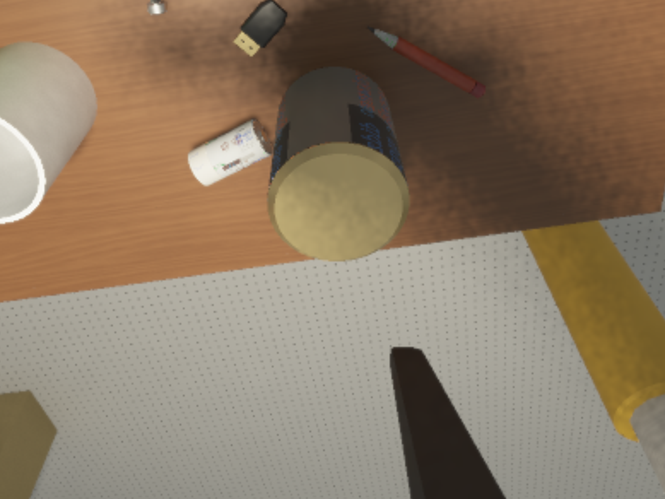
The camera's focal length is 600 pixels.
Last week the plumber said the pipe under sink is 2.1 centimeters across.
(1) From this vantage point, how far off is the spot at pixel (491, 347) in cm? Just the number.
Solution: 142.3
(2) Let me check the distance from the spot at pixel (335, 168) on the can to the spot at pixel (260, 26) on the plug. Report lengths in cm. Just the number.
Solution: 11.7
